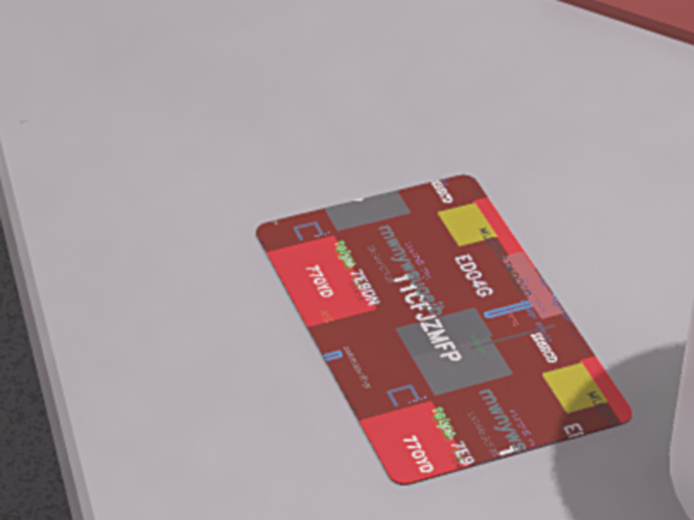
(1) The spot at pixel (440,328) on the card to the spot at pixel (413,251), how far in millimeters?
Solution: 26 mm
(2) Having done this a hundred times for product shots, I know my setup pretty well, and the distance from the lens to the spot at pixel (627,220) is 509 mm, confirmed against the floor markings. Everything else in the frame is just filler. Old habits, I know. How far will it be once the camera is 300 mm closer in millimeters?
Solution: 209 mm
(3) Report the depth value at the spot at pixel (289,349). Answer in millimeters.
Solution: 476 mm
